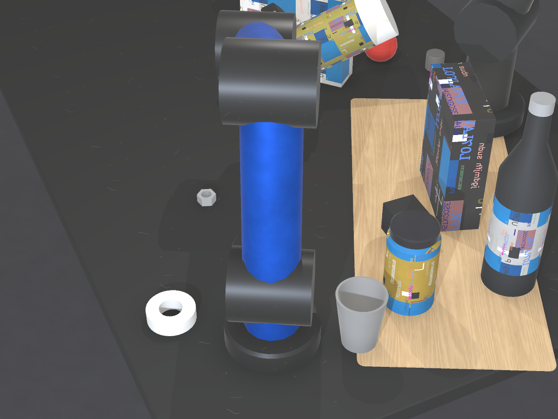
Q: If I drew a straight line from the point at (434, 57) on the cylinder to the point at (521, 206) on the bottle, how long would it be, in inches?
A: Just about 23.7 inches.
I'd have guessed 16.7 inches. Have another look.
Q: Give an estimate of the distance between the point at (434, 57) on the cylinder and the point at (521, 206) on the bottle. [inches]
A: ~23.7 inches
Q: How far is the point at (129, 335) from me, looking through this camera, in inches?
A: Looks like 50.8 inches.
